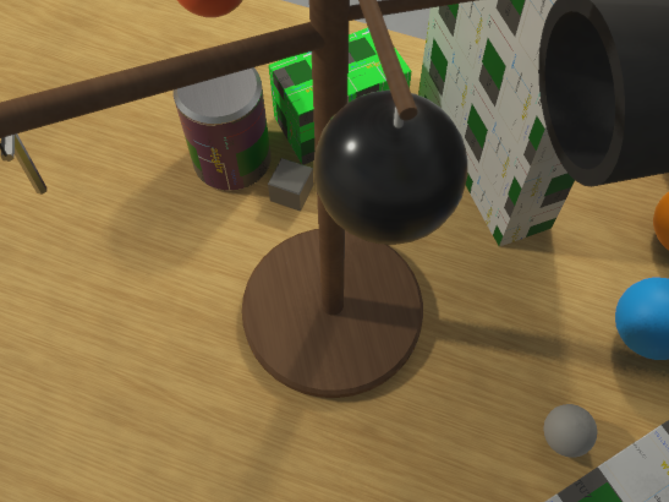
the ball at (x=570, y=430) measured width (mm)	37
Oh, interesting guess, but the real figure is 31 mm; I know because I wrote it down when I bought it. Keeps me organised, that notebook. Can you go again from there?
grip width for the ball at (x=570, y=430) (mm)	31
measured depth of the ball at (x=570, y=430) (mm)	479
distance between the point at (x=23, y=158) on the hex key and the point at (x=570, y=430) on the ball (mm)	356
